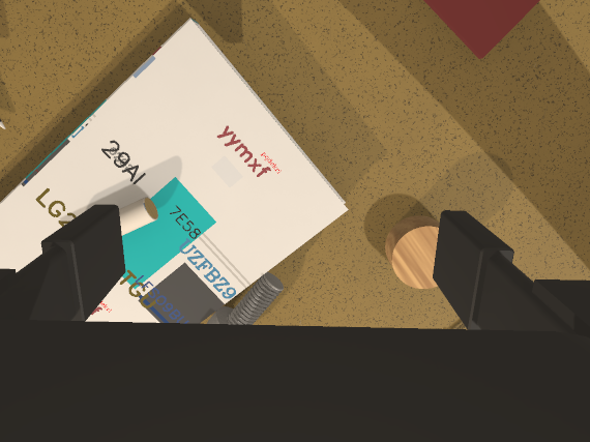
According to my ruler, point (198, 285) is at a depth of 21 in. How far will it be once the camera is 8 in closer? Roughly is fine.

13 in

